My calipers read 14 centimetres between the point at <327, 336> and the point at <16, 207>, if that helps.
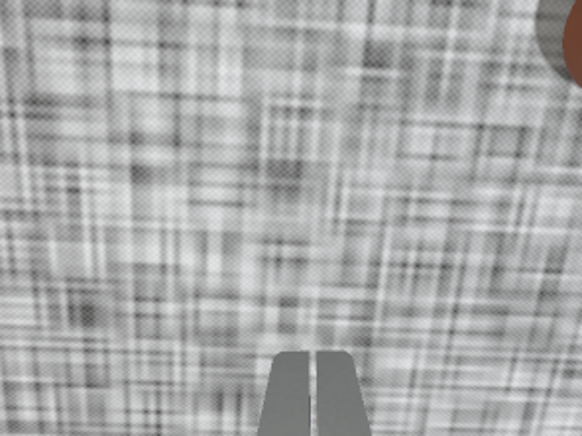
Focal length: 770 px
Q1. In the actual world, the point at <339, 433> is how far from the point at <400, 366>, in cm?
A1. around 25.3 centimetres

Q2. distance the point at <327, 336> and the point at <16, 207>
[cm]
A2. 14 centimetres

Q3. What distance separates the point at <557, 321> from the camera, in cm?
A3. around 34 centimetres

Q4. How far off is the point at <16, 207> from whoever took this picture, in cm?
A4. around 31 centimetres

